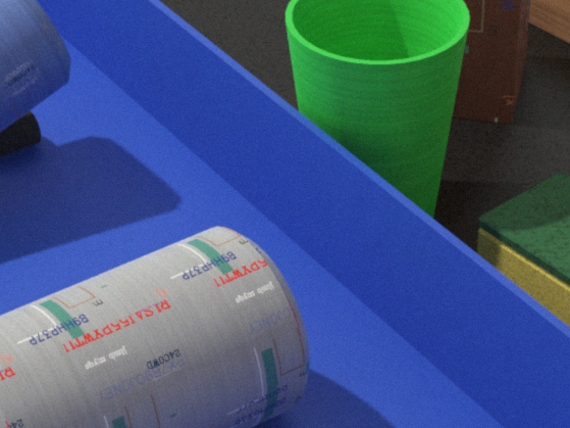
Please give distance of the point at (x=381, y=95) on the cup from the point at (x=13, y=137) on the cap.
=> 21.4cm
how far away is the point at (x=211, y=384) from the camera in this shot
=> 68.6cm
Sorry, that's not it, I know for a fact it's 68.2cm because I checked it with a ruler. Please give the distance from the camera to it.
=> 68.2cm
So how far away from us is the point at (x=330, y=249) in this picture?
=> 81.3cm
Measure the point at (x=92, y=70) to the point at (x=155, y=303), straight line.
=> 30.9cm
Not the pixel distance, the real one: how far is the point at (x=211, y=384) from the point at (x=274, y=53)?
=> 33.8cm
